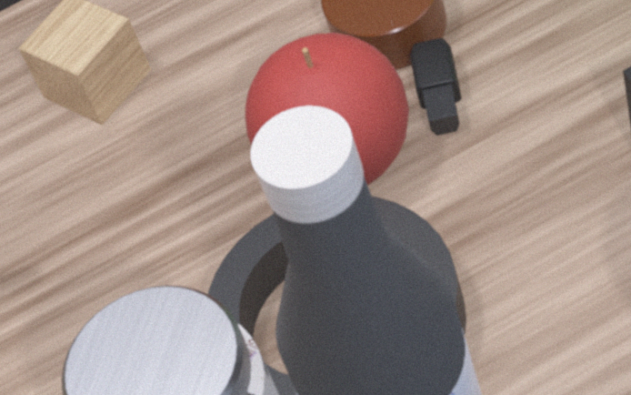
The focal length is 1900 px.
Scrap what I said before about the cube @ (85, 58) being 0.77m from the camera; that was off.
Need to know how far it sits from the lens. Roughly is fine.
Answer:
0.86m.
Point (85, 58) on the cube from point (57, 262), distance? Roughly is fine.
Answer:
0.09m.
